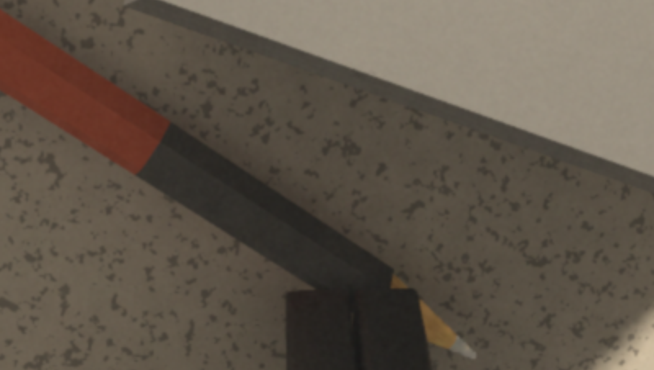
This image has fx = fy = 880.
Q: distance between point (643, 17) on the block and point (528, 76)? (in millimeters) 8 mm
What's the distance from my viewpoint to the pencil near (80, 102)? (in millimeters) 122 mm
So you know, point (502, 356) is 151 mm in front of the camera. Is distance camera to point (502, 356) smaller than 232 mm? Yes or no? Yes
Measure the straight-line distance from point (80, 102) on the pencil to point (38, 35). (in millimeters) 11 mm
